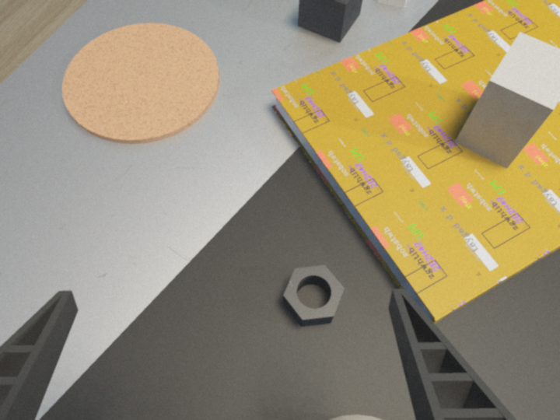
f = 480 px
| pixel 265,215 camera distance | 0.26 meters |
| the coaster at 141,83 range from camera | 0.3 meters |
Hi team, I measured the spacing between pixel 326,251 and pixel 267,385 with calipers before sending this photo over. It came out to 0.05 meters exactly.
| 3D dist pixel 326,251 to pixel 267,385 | 0.05 meters |
